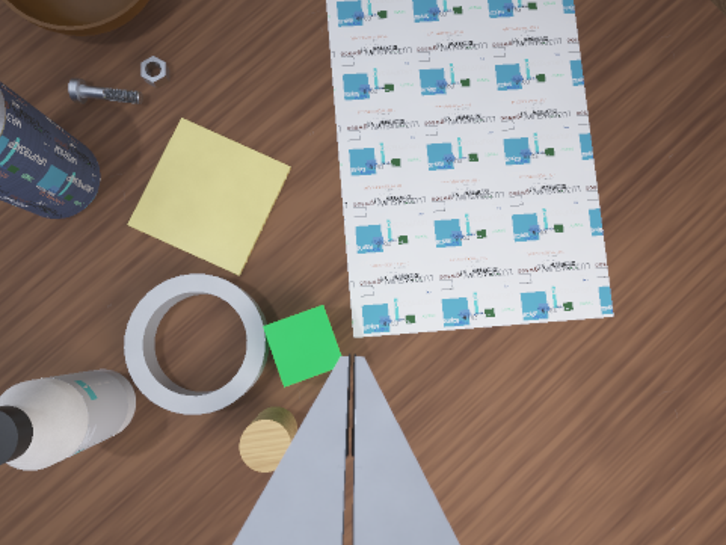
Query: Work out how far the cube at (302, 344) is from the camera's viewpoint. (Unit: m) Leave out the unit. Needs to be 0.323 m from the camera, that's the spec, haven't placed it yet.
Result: 0.338
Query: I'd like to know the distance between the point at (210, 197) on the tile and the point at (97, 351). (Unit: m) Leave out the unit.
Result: 0.148
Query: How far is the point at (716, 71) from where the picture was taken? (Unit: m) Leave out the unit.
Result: 0.432
